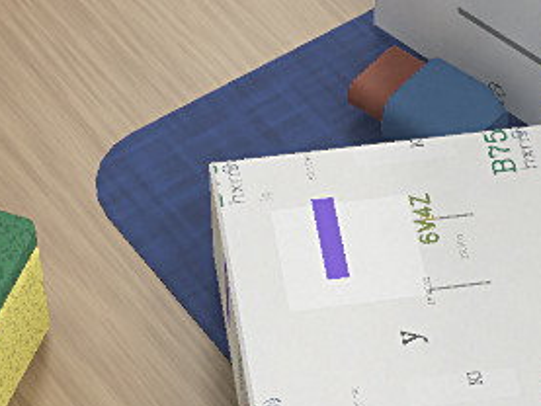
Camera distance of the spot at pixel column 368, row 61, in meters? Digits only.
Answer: 0.446
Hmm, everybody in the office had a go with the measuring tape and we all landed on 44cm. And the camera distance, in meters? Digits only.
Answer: 0.44
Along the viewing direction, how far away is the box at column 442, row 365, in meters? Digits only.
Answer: 0.358
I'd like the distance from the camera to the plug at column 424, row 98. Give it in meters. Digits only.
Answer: 0.417
